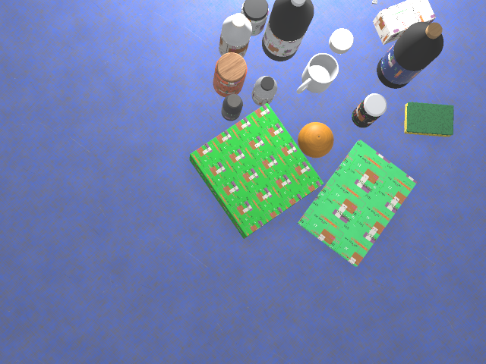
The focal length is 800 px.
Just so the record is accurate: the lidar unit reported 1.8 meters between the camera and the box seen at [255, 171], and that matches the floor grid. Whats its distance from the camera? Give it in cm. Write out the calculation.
Depth ≈ 180.0 cm (from the question)
Answer: 180.0 cm
